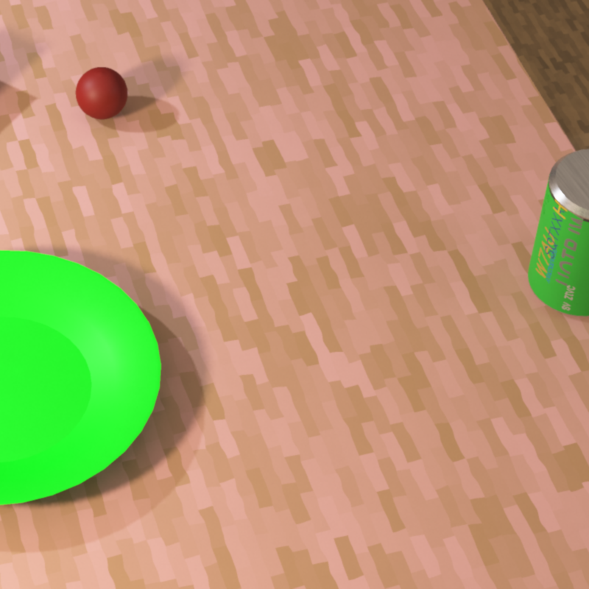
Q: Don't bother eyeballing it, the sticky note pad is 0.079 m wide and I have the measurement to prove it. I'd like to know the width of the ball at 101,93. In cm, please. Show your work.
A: Depth ≈ 146.6 cm
Edge pixels: (76, 93), (127, 93)
Span in pixels = 127 − 76 = 51 px
Focal length ≈ 1810 px
Physical span = depth × span in pixels ÷ focal length = 146.6 × 51 ÷ 1810 = 4.1 cm
